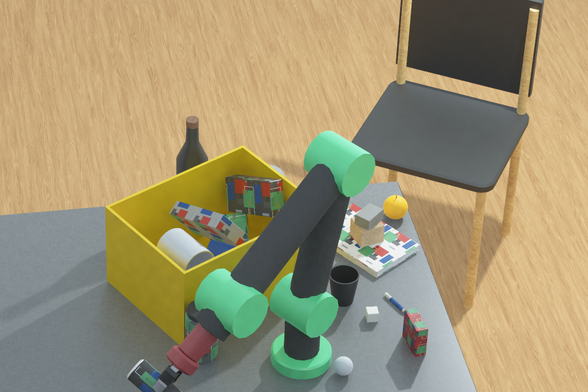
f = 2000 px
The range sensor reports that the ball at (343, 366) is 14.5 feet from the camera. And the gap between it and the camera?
14.5 feet
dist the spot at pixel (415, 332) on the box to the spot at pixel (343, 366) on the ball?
0.6 feet
